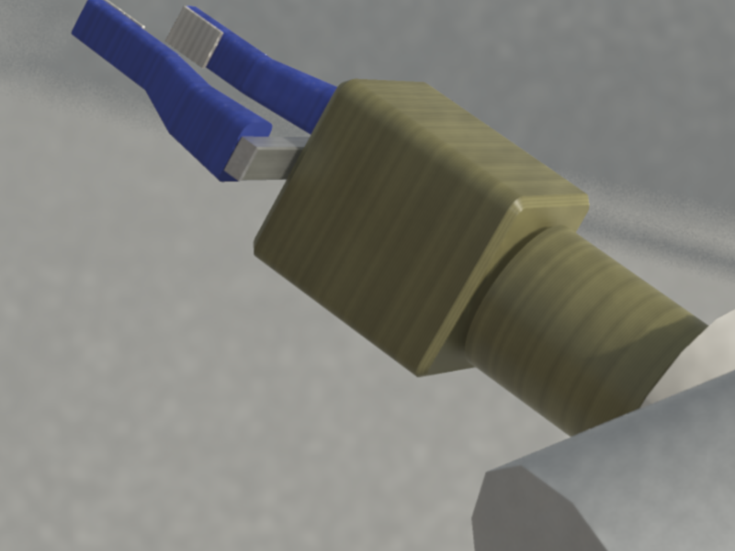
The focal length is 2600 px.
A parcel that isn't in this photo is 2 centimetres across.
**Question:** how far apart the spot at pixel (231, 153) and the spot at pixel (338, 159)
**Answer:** 2.8 centimetres

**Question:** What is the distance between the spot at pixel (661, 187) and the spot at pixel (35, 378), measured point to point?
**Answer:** 28.6 centimetres

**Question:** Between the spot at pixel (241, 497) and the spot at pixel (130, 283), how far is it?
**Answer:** 12.6 centimetres

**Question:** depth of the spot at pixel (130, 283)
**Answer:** 109.5 centimetres

